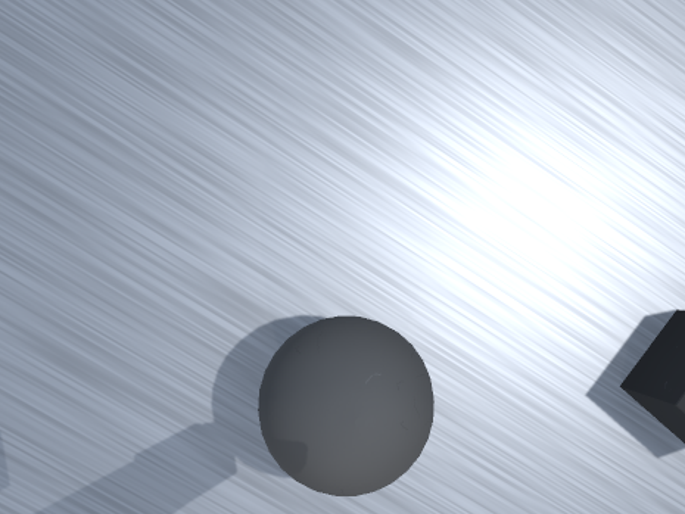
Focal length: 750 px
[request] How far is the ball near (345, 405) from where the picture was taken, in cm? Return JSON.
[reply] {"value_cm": 21.6}
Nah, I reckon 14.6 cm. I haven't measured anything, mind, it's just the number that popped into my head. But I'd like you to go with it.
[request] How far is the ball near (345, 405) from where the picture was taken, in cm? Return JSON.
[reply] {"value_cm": 21.6}
